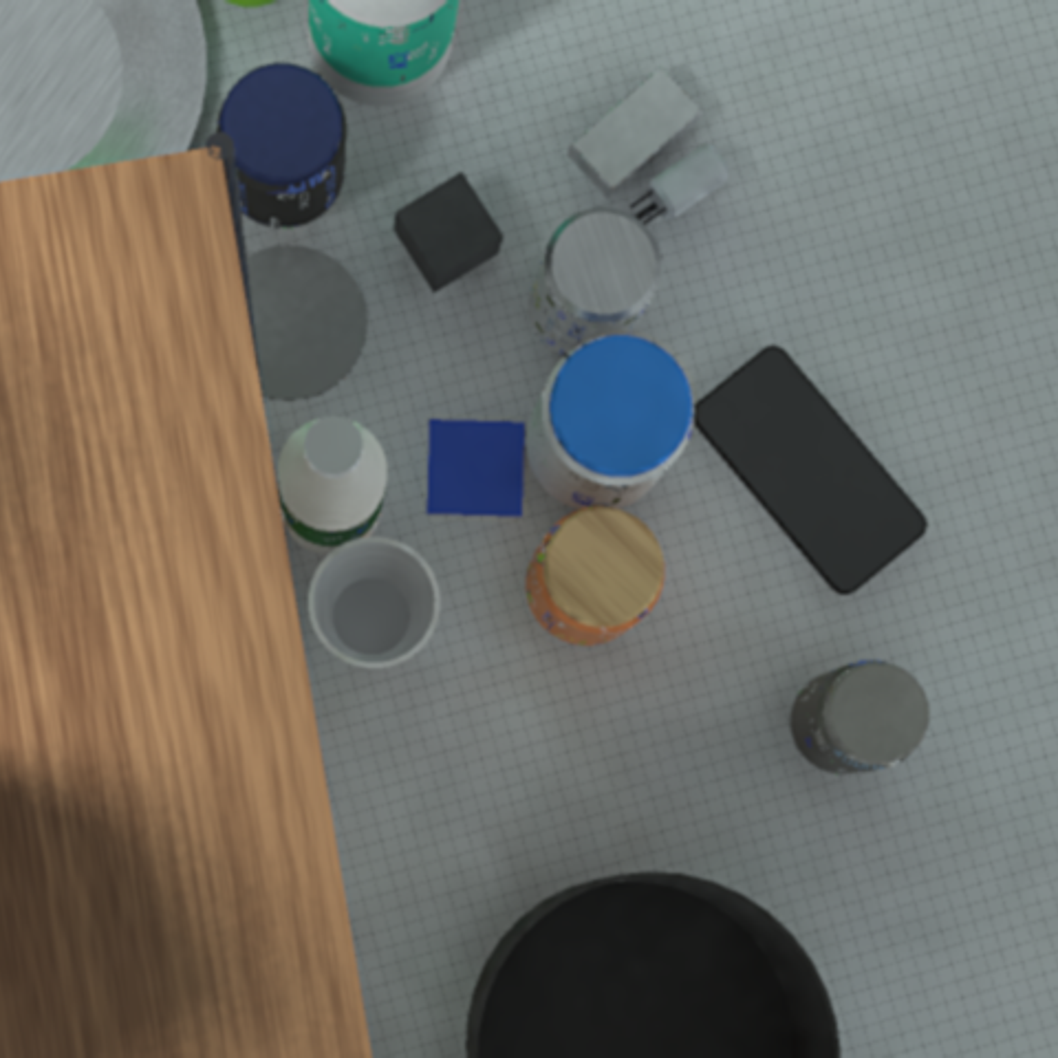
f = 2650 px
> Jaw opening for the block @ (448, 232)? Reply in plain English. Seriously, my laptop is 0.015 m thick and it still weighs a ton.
The block @ (448, 232) measures 0.05 m across.
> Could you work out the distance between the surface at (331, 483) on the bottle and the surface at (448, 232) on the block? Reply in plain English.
The surface at (331, 483) on the bottle and the surface at (448, 232) on the block are 0.24 m apart.
